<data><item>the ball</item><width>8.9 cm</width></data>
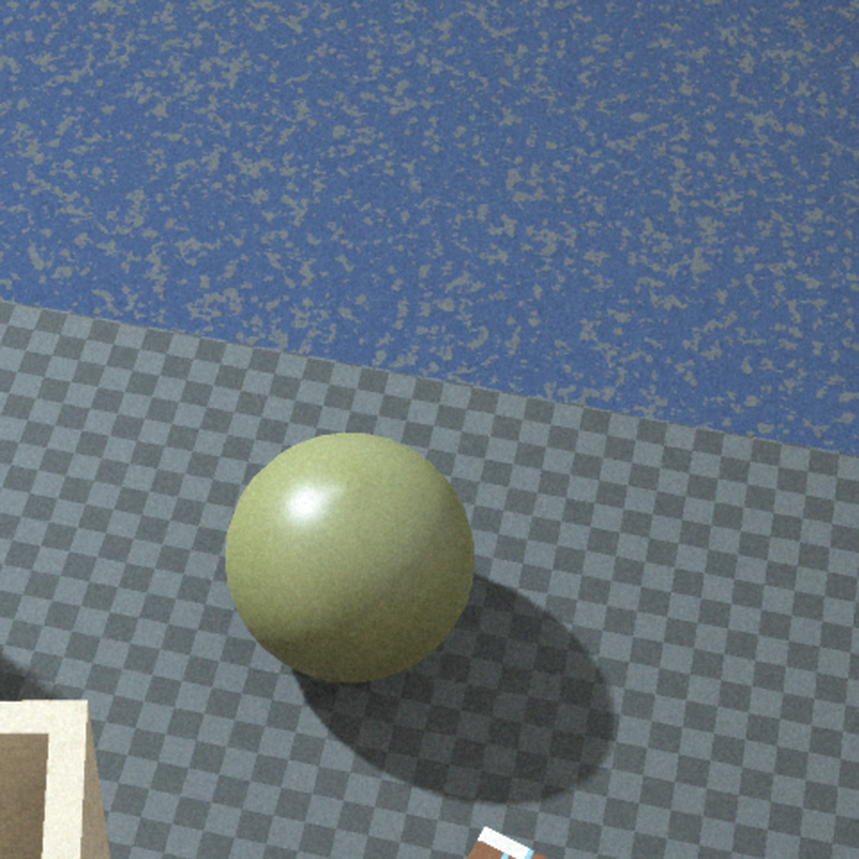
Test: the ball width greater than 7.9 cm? yes
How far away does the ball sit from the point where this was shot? ~76.6 cm
